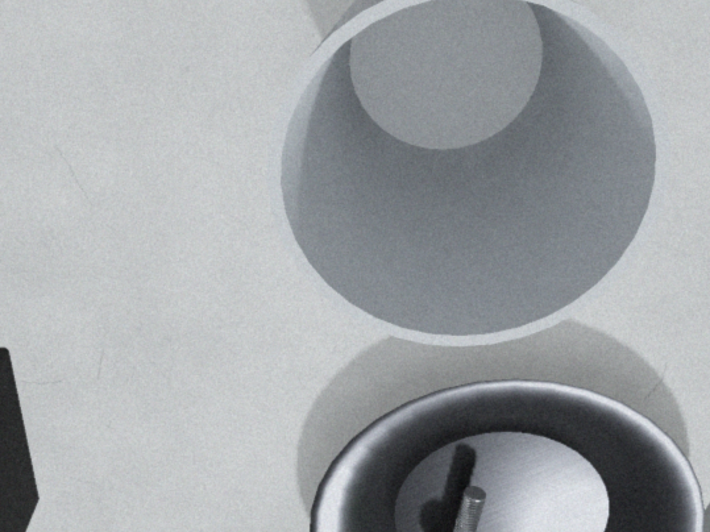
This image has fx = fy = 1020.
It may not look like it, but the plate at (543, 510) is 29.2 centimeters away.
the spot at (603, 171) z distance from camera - 19.2 centimeters
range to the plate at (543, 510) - 29.2 centimeters
